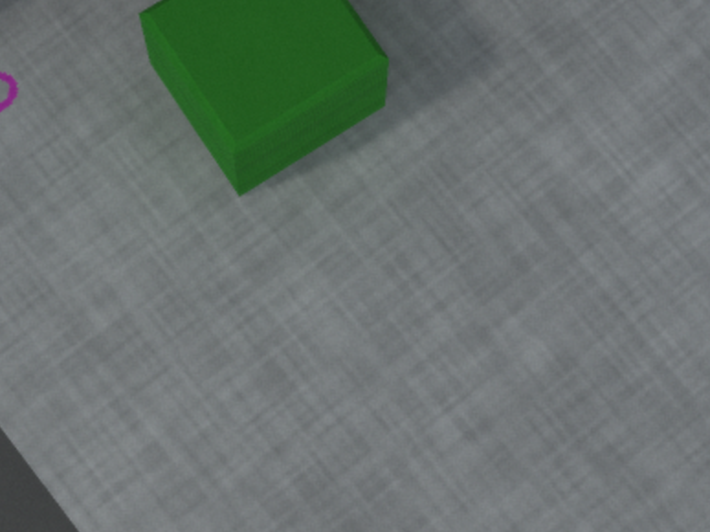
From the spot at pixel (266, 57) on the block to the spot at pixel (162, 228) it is 43 millimeters.
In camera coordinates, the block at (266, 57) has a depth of 384 millimeters.
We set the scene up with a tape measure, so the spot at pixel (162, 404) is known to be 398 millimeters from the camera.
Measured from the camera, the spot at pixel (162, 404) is 398 millimeters away.
